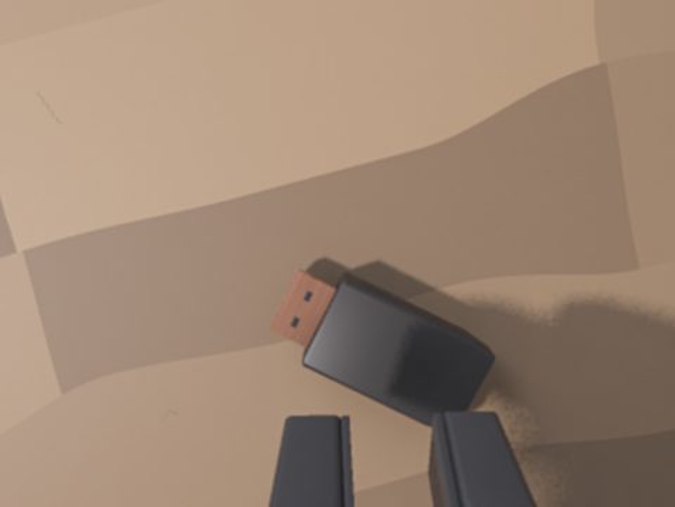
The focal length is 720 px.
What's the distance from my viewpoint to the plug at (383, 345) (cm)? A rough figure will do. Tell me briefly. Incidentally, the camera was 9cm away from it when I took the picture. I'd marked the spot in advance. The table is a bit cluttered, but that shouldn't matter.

Measured from the camera, the plug at (383, 345) is 9cm away.

